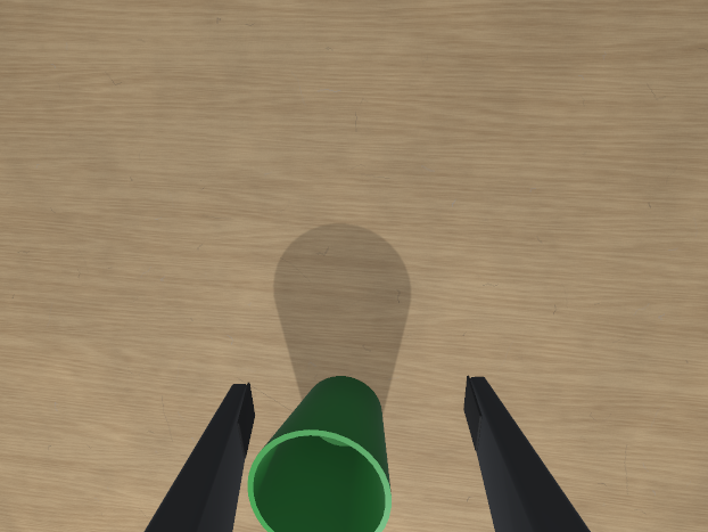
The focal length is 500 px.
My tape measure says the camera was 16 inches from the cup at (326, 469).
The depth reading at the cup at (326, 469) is 16 inches.
